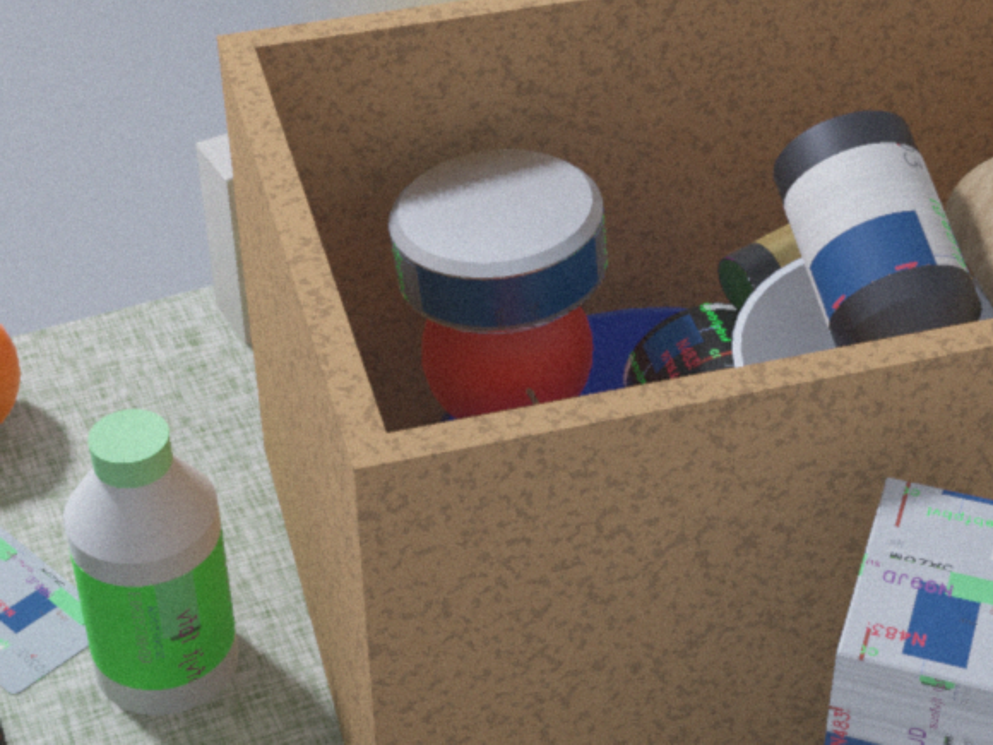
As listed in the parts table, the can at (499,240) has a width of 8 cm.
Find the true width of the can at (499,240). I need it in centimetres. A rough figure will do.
8 cm
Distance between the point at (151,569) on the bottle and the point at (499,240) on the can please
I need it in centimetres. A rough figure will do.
18 cm
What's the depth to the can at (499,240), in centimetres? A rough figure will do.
77 cm
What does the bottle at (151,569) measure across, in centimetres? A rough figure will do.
6 cm
